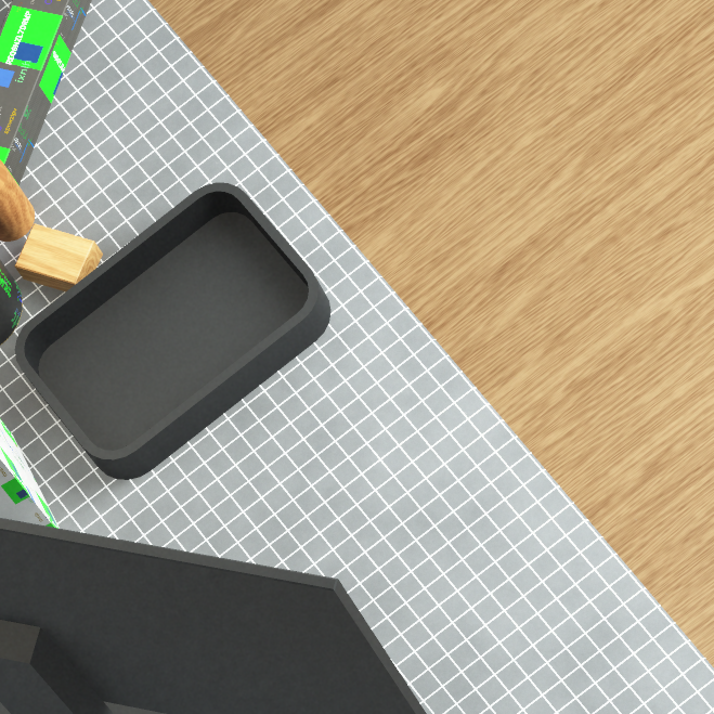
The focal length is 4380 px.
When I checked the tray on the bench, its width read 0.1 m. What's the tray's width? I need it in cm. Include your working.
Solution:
Physical size = 10.0 cm (given)
No estimate is needed, so the answer is 10.0 cm.
